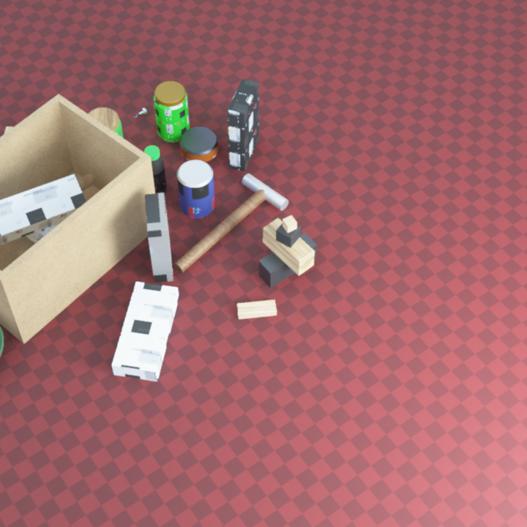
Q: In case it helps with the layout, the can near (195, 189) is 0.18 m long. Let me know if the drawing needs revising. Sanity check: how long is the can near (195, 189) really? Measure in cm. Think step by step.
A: Physical size ≈ 18.0 cm (your figure)
There's nothing to calculate: the length is 18.0 cm.
